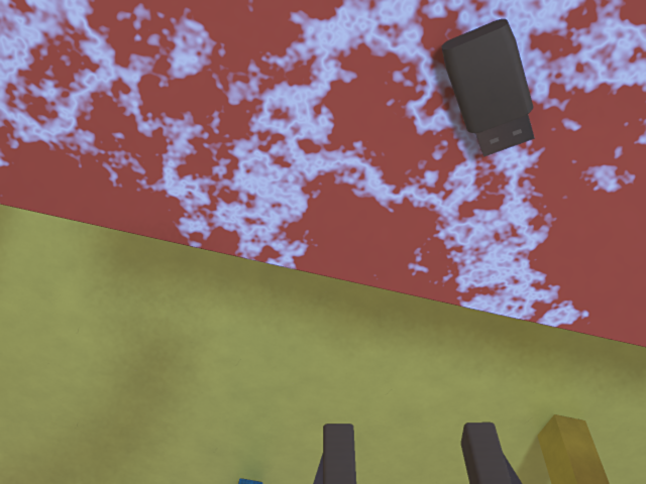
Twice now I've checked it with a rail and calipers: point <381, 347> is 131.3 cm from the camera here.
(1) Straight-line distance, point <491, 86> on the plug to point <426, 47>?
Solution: 2.2 cm
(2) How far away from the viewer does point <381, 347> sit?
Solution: 131.3 cm
